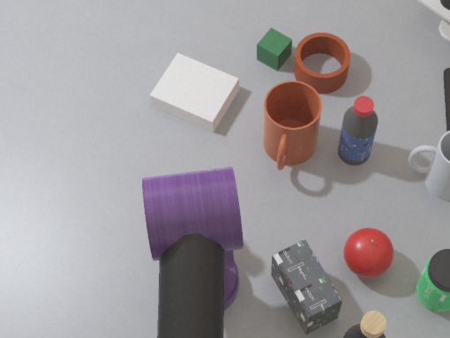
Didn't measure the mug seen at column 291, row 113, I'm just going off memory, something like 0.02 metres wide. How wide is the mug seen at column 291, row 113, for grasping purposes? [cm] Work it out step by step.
Distance from the camera ≈ 132.6 cm
Opposite edges: (264, 124), (319, 126)
Apparent size = sqrt((319 - 264)^2 + (126 - 124)^2) = 55 px
Focal length ≈ 860 px
Real size = distance from the camera * apparent size / focal length = 132.6 * 55 / 860 = 8.5 cm
